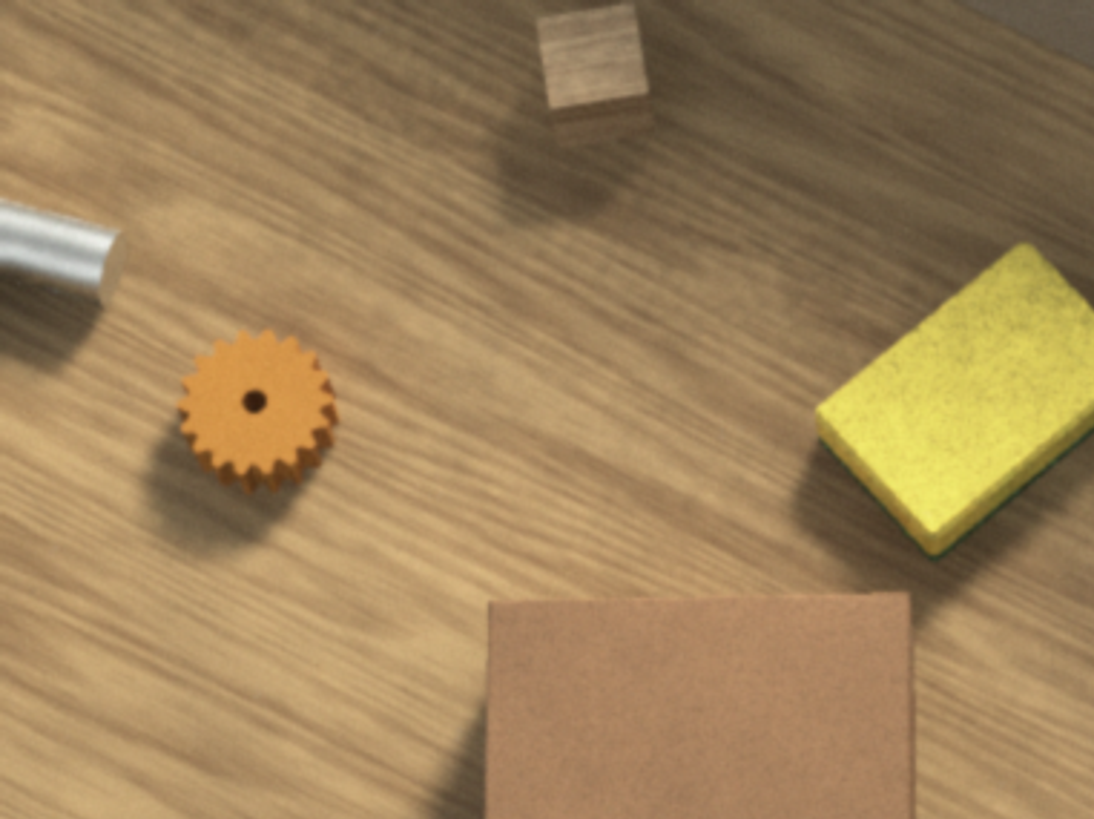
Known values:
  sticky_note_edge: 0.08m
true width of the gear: 0.05m.
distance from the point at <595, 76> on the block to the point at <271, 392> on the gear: 0.16m.
